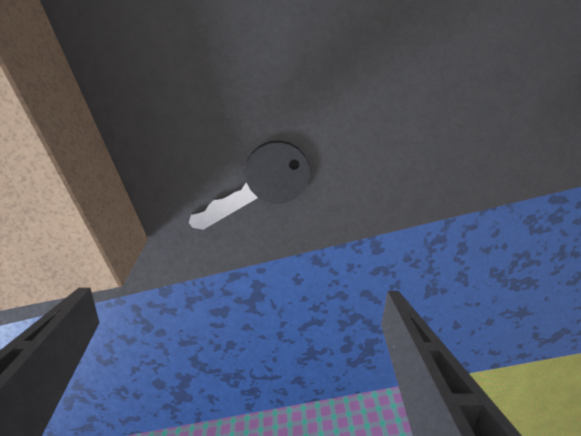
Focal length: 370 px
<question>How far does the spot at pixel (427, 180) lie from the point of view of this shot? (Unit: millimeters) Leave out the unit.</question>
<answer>148</answer>
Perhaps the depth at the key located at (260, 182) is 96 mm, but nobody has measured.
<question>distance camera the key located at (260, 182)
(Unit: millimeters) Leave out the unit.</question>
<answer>141</answer>
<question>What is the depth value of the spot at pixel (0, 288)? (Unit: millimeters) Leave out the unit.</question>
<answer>123</answer>
